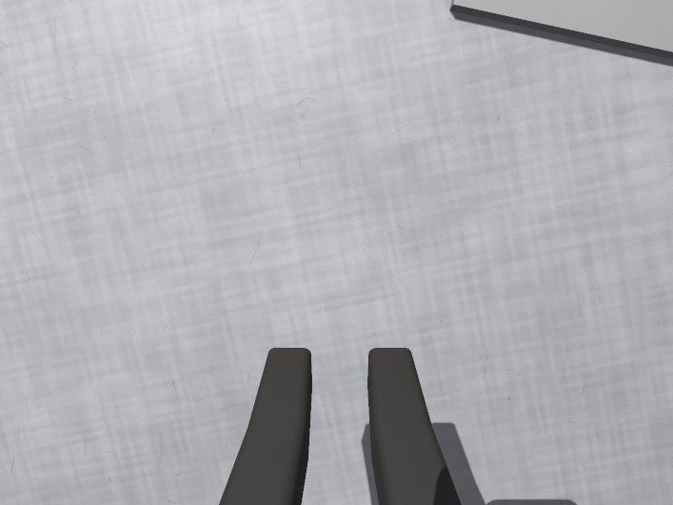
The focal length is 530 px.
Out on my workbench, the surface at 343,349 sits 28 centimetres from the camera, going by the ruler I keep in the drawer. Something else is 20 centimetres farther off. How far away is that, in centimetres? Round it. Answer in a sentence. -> It works out to 48 centimetres.
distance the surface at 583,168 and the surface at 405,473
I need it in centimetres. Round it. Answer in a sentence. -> The straight-line distance between the surface at 583,168 and the surface at 405,473 is 20 centimetres.
